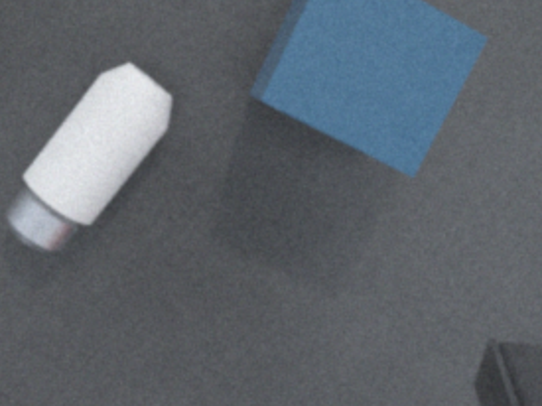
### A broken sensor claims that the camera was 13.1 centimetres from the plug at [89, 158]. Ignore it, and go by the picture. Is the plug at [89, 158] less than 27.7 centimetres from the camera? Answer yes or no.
yes

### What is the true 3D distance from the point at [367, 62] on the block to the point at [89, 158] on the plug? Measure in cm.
7.4 centimetres

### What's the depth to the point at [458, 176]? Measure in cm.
21.2 centimetres

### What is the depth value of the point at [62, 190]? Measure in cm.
18 centimetres

